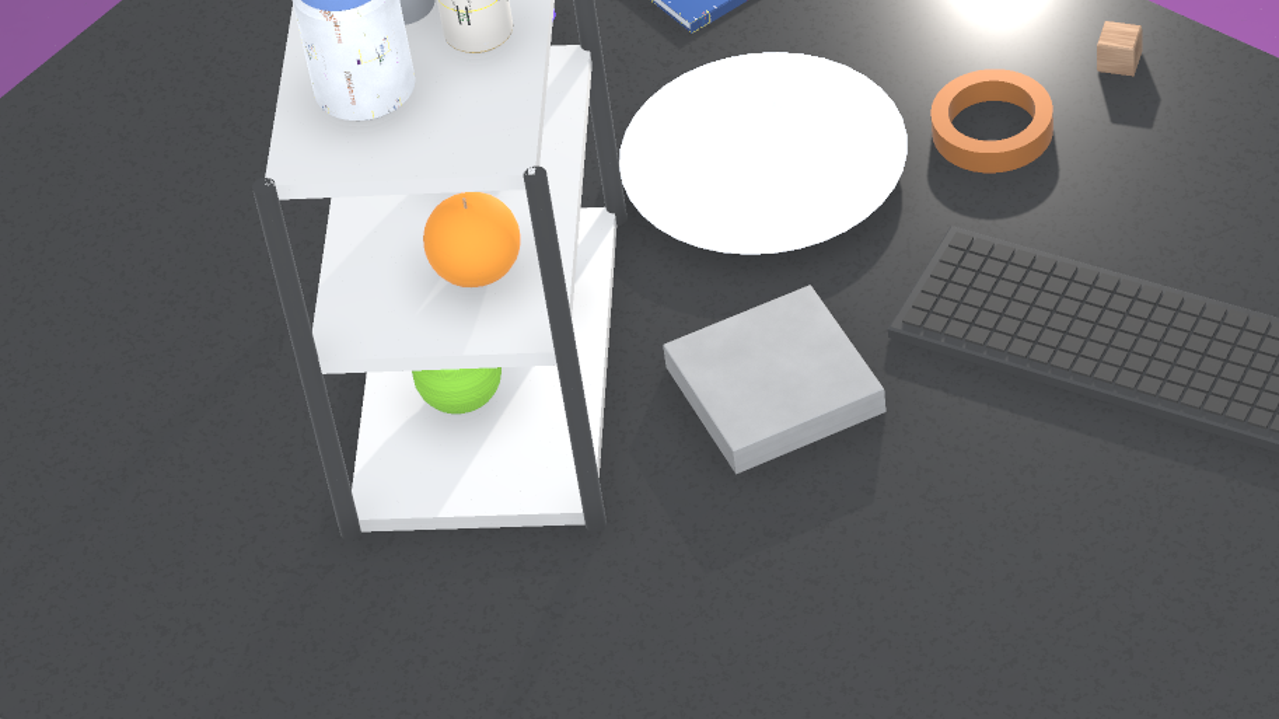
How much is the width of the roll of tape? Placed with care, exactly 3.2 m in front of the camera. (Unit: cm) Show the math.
Depth = 320.0 cm, as given
Edges: (932, 120), (1052, 120)
Size in pixels = 1052 - 932 = 120 px
Focal length: about 3700 px
Physical size = depth * size in pixels / focal length = 320.0 * 120 / 3700 = 10.4 cm
